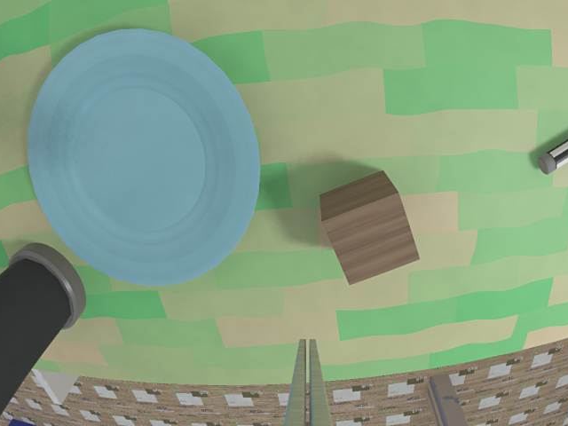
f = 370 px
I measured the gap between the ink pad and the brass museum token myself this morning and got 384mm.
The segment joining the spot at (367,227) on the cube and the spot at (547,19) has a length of 210mm.
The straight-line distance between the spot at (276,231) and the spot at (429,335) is 172mm.
